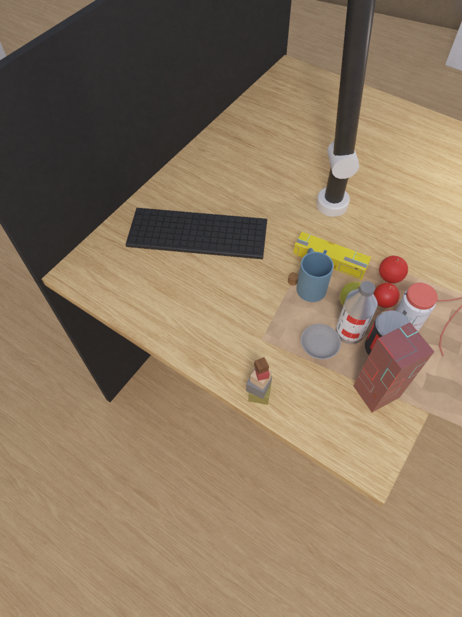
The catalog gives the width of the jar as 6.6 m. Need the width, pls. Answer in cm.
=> About 6.6 centimeters, going by the photo. Is 6.6 m a typo?
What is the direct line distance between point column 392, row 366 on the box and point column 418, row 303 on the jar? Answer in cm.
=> ~22.5 centimeters
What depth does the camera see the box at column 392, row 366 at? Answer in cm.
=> Looks like 87.9 centimeters.
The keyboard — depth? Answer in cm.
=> Its depth is about 128.3 centimeters.
